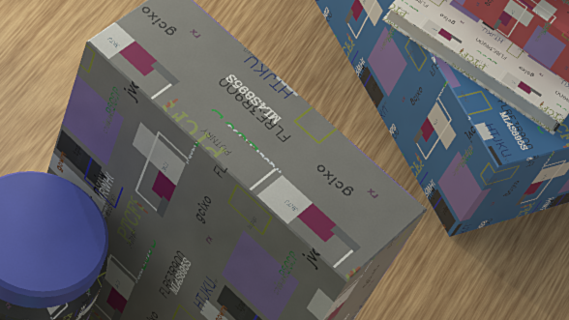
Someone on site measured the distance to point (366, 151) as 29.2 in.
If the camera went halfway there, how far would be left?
14.6 in
